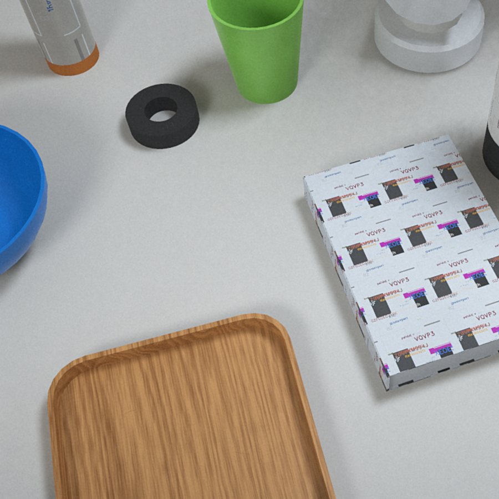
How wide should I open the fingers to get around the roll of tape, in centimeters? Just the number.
6.6
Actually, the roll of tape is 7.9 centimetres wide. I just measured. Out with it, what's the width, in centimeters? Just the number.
7.9
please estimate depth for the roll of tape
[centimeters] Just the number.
89
